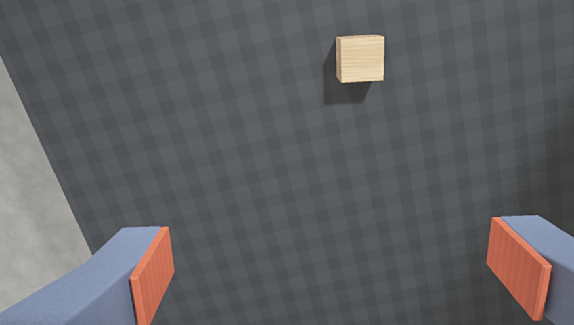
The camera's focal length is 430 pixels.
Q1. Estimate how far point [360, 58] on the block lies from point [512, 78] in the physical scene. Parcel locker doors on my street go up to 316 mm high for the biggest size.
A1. around 140 mm

